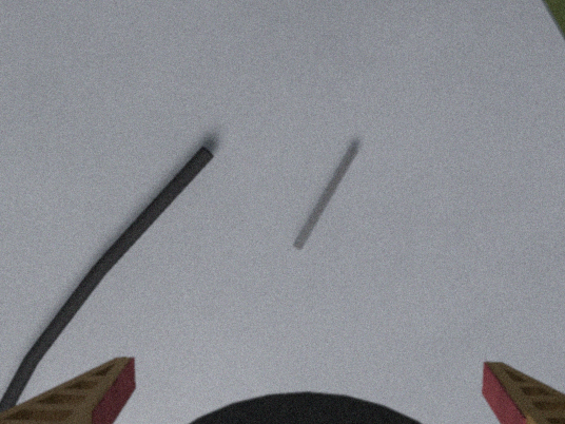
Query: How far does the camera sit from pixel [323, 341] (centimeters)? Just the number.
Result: 26
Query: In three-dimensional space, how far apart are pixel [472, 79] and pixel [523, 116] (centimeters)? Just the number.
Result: 2.6
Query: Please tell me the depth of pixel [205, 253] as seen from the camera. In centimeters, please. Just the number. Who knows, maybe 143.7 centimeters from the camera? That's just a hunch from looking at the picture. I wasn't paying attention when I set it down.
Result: 25.4
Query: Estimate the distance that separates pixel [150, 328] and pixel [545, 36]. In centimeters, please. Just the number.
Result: 20.5
